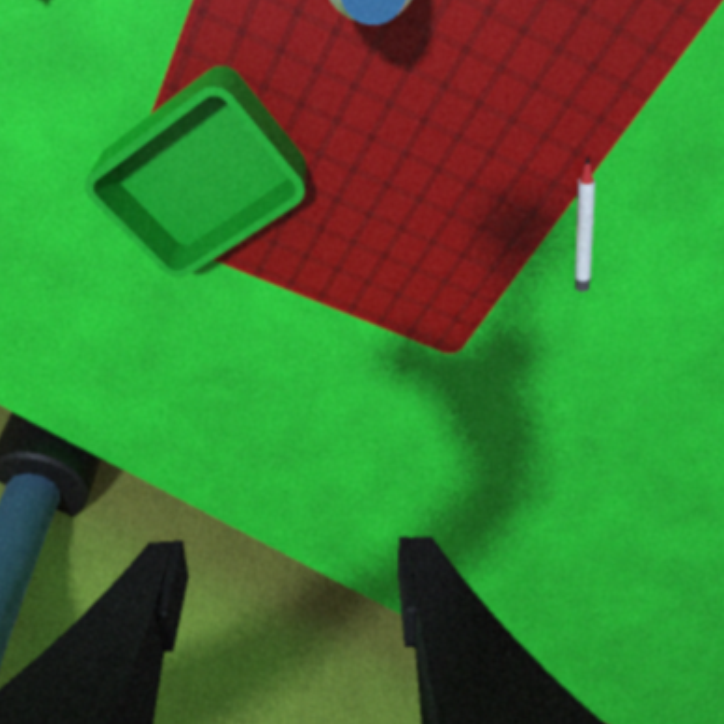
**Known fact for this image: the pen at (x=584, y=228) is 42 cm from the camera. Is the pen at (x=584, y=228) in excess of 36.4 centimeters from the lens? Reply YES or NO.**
YES

